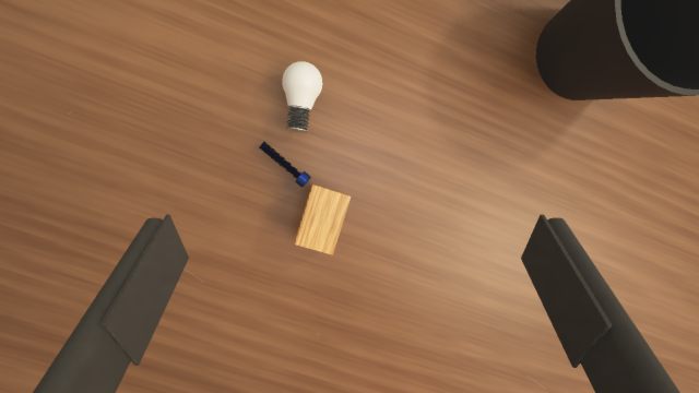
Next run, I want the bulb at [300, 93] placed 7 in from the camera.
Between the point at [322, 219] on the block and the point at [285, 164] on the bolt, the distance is 1.8 in.
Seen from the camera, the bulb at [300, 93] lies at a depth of 8.2 in.
